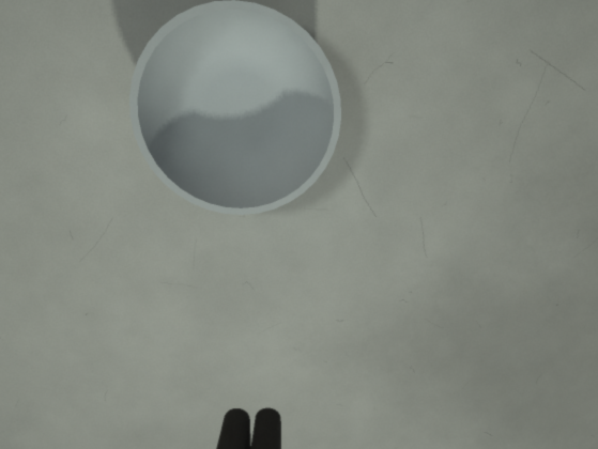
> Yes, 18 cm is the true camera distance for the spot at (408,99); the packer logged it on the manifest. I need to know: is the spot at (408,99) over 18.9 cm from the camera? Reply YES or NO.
NO.
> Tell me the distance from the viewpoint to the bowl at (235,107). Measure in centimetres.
17.2
